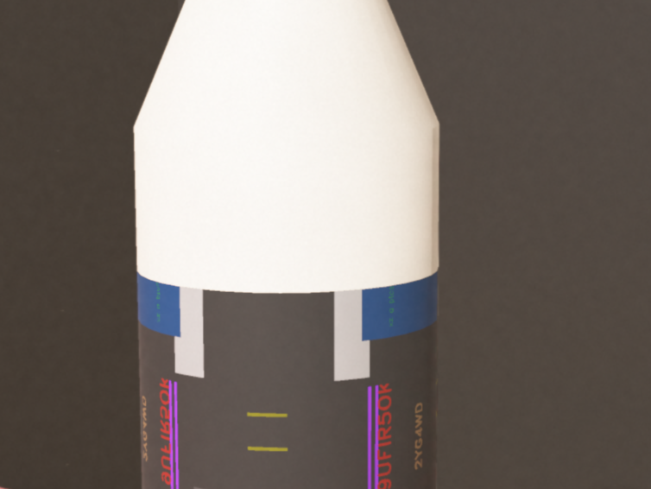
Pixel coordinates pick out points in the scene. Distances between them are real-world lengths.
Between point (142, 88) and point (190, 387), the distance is 270.9 centimeters.
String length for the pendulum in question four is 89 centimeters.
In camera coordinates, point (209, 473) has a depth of 36.6 centimeters.
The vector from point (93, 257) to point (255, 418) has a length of 279.8 centimeters.
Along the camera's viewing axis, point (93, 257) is 312.1 centimeters out.
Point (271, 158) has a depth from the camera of 35.1 centimeters.
